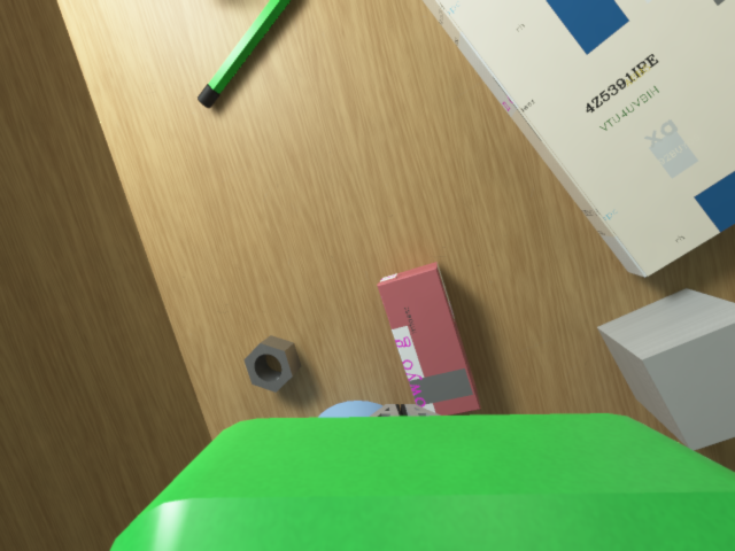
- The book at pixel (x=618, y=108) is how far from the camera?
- 7.3 in from the camera.
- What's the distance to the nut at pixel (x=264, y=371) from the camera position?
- About 10.3 in.
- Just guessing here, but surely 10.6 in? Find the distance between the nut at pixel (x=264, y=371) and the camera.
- Approximately 10.3 in.
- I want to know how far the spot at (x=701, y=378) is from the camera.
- Its depth is about 6.6 in.
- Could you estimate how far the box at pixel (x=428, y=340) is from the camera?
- Approximately 8.5 in.
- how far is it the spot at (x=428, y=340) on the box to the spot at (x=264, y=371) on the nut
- Somewhere around 4.9 in.
